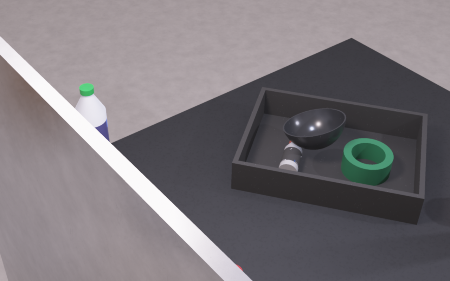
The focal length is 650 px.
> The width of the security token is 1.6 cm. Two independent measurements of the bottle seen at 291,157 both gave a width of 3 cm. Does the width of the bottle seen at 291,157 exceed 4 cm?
Nope.
